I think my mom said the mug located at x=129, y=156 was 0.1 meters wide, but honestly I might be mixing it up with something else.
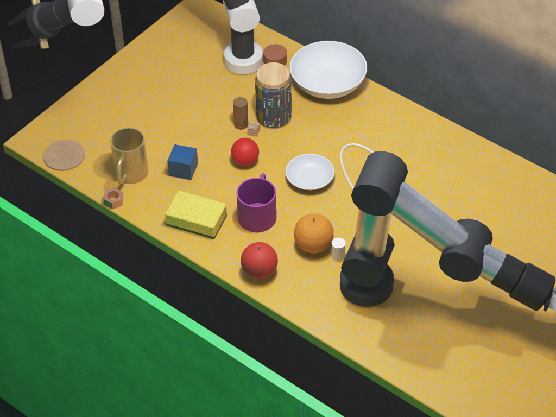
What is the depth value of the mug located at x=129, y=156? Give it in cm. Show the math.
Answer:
Real size ≈ 7.1 cm
Edges: (113, 158), (145, 153)
Apparent size = √((145 - 113)² + (158 - 153)²) = 32 px
Focal length ≈ 1400 px
Depth = focal length × real size / apparent size = 1400 × 7.1 / 32 = 310.6 cm
